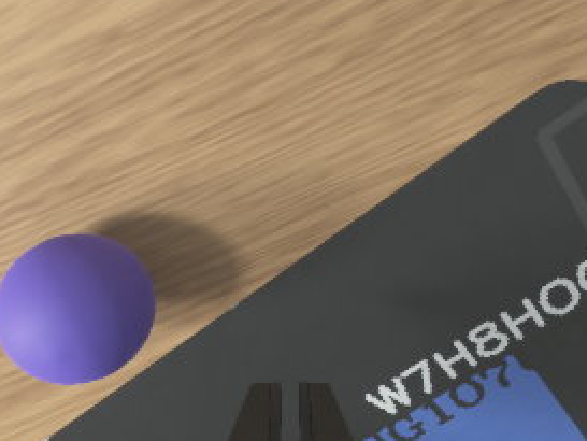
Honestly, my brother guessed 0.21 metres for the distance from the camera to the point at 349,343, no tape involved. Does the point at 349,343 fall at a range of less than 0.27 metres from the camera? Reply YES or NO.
YES
